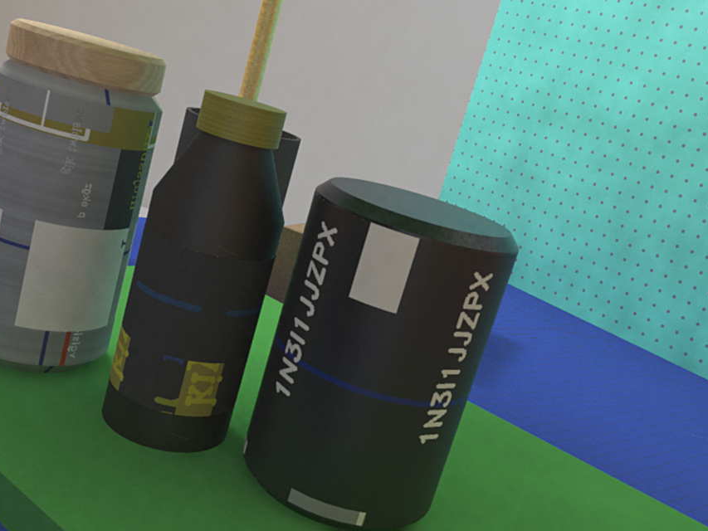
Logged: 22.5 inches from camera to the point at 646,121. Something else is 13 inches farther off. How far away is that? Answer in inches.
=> It works out to 35.5 inches.
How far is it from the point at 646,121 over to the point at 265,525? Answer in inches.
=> Straight-line distance, the point at 646,121 to the point at 265,525: 18.2 inches.
